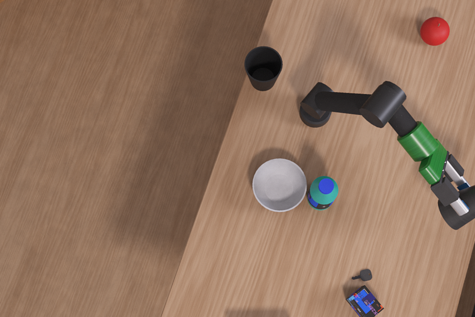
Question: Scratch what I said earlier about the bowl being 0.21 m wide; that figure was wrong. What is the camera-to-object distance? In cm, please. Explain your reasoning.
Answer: Physical span ≈ 11.5 cm
Edge pixels: (260, 204), (298, 166)
Span in pixels = √((298 - 260)² + (204 - 166)²) = 54 px
Focal length ≈ 690 px
Distance = focal length × physical span / span in pixels = 690 × 11.5 / 54 = 146.9 cm
